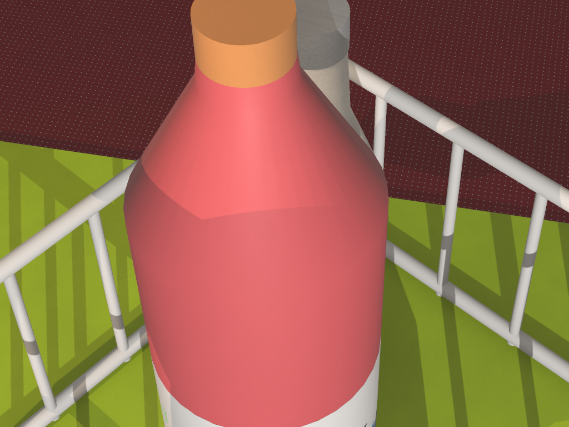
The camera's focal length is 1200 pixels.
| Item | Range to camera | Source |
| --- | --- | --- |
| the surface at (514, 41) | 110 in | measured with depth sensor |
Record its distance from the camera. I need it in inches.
110 in.

